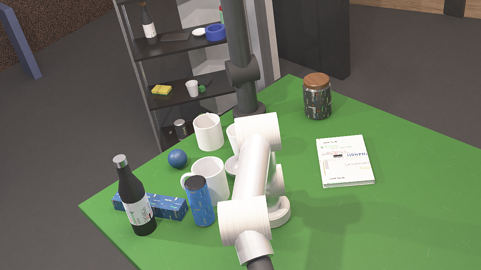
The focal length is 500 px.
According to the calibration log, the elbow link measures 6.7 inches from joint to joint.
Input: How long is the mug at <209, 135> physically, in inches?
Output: 4.6
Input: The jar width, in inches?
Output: 3.2
